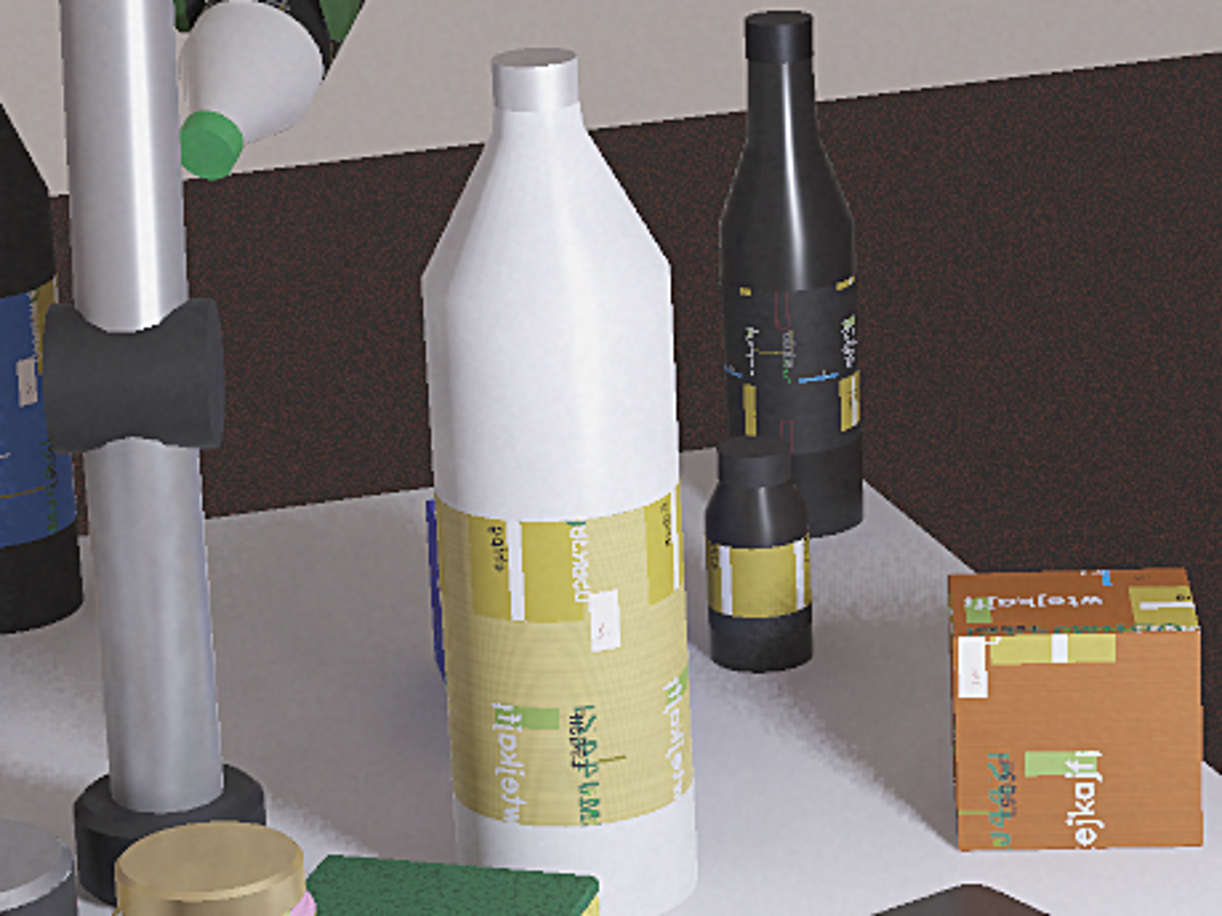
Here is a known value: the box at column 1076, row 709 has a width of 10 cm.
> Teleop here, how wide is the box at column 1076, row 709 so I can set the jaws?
10 cm
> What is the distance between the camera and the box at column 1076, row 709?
about 183 cm
